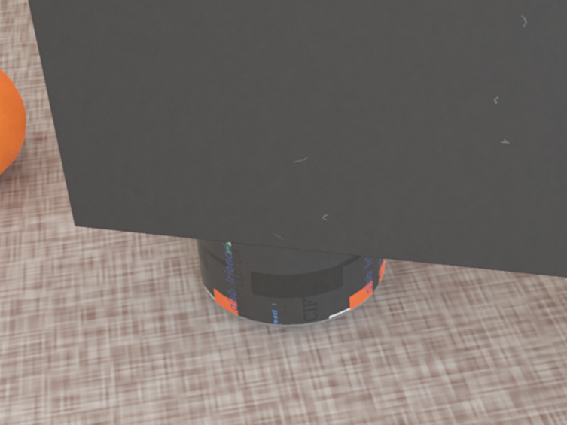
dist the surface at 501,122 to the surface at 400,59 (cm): 2.3
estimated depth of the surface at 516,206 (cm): 22
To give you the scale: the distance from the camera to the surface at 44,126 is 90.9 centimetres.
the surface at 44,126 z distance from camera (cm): 90.9
